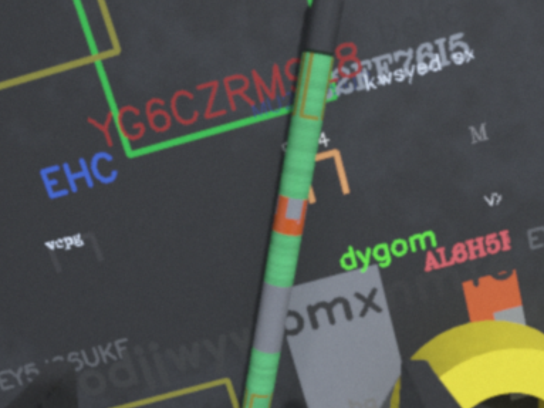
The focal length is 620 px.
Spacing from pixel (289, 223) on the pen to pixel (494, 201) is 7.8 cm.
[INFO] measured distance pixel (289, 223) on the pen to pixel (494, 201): 7.8 cm
